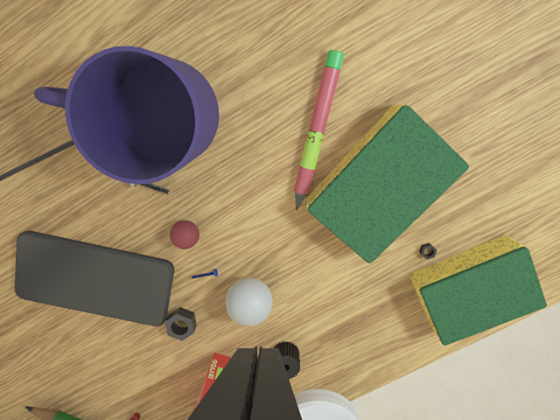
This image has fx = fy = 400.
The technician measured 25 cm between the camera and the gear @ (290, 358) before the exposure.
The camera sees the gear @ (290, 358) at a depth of 25 cm.
